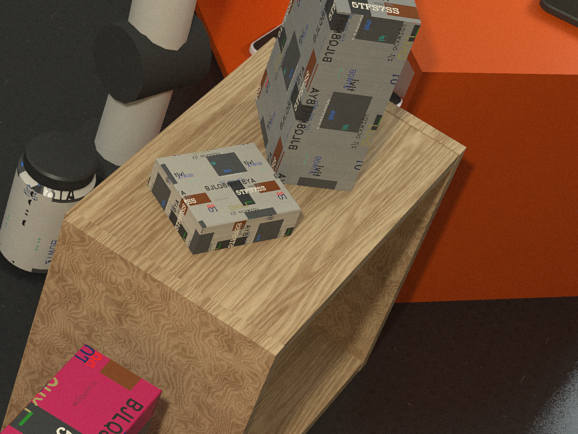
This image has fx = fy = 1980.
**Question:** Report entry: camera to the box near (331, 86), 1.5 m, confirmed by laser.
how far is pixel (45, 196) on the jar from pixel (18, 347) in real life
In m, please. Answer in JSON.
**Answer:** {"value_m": 0.13}

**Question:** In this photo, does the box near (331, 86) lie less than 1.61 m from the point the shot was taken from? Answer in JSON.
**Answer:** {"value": true}

